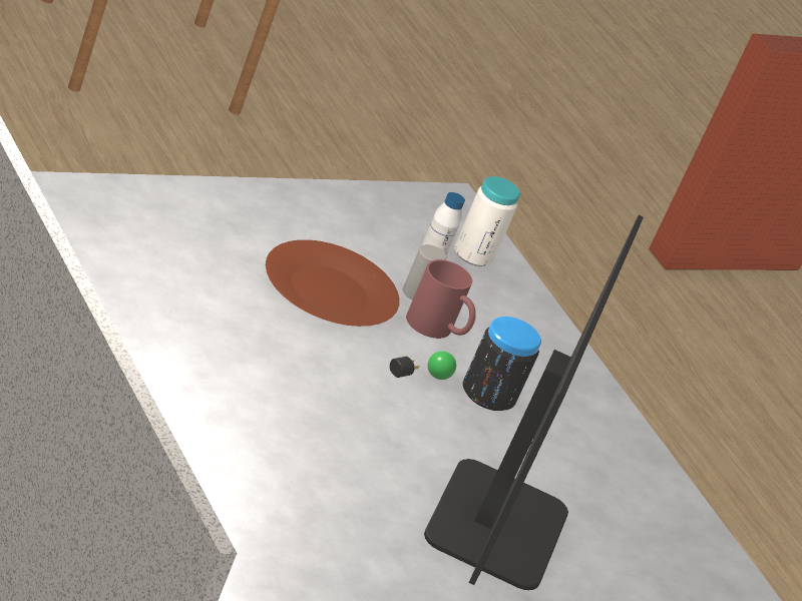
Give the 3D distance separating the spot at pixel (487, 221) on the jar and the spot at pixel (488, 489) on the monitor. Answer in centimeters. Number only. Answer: 59
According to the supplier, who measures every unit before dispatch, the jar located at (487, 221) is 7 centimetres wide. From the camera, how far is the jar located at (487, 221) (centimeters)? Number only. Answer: 394
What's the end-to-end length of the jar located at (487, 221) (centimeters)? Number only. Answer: 16
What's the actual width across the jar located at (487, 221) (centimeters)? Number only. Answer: 7
